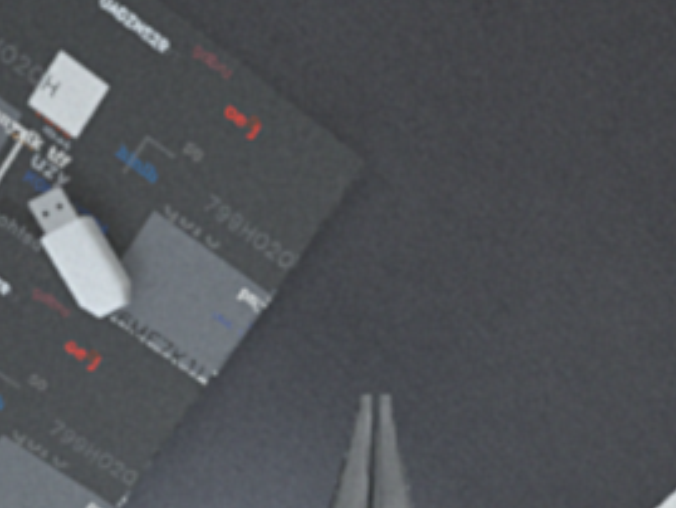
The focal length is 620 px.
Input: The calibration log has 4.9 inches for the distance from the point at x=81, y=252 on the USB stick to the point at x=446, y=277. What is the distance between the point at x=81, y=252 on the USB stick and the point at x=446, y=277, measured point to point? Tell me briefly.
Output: Using the given value, 4.9 inches.
